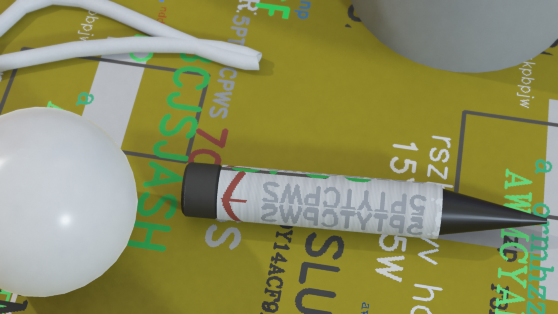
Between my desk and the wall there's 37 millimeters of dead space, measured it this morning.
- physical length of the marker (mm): 116
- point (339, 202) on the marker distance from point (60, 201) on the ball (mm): 88
